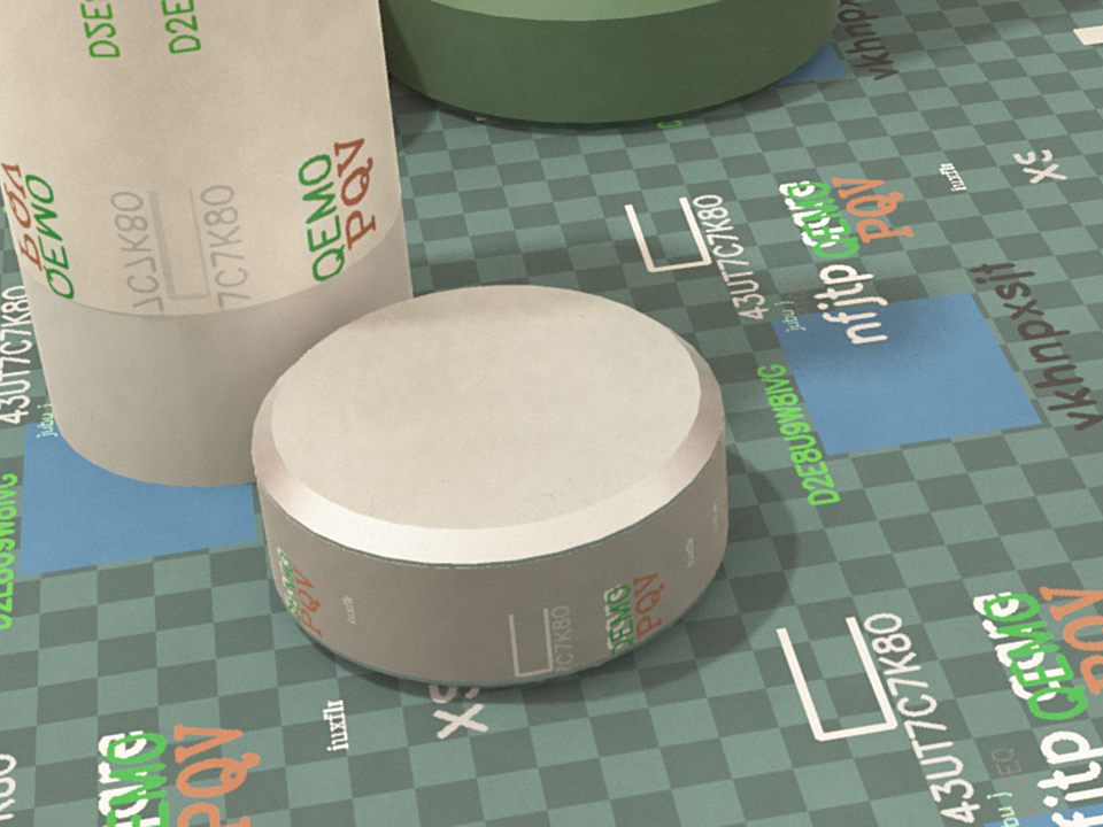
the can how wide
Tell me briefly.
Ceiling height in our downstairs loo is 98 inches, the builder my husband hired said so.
Measured across, the can comes to 3.2 inches.
